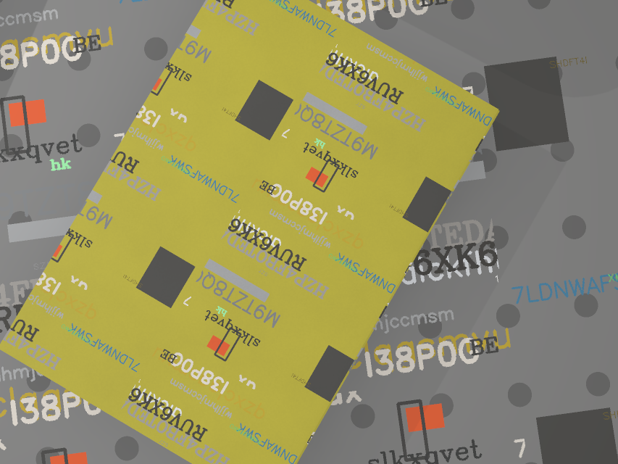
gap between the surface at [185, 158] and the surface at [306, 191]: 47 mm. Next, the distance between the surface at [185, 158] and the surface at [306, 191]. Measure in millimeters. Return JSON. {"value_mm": 47}
